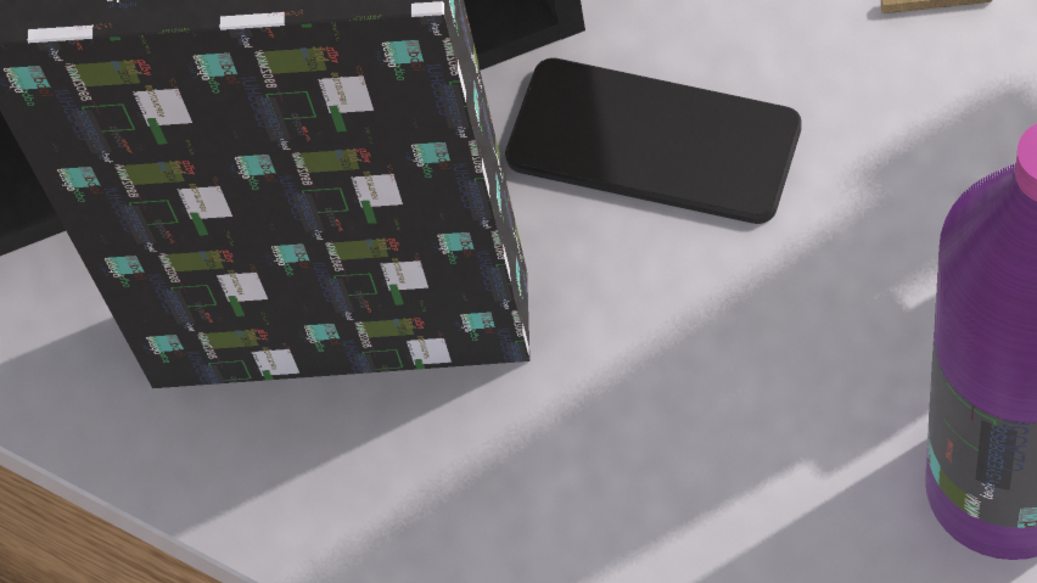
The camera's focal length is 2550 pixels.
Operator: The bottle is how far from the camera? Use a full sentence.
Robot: The bottle is at a depth of 107.6 centimeters.
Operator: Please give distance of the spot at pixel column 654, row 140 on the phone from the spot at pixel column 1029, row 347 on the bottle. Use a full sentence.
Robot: The direct distance between the spot at pixel column 654, row 140 on the phone and the spot at pixel column 1029, row 347 on the bottle works out to 37.4 centimeters.
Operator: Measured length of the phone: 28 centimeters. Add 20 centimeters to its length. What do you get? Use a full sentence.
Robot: That comes to 48 centimeters.
